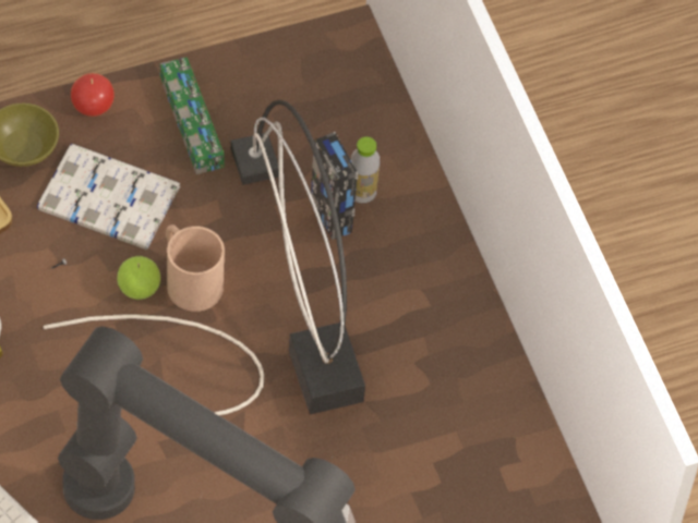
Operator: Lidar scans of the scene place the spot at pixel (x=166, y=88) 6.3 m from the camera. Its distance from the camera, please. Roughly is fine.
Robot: 6.3 m
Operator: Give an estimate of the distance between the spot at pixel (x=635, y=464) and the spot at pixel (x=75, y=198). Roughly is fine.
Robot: 1.3 m
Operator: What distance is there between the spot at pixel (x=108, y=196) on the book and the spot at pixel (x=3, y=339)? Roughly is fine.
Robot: 0.4 m
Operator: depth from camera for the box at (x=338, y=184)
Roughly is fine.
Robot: 6 m
